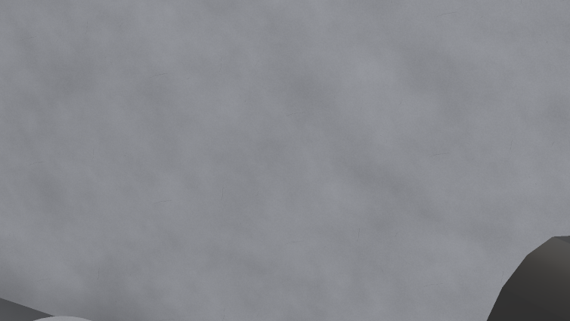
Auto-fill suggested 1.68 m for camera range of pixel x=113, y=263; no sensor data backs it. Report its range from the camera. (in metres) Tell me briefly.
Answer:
That's 1.52 m.
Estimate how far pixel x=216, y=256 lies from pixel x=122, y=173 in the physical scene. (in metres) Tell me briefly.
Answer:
Somewhere around 0.08 m.
